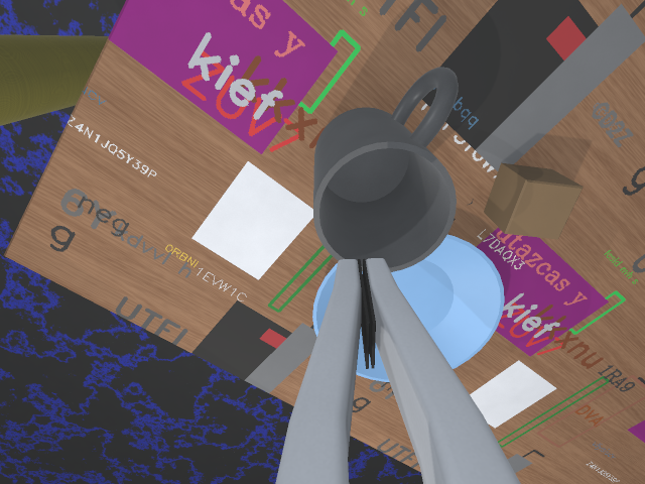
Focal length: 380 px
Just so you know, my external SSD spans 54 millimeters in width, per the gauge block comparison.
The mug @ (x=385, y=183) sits 277 millimeters from the camera.
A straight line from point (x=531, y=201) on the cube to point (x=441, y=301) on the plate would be 119 millimeters long.
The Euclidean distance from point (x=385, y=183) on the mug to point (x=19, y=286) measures 1392 millimeters.
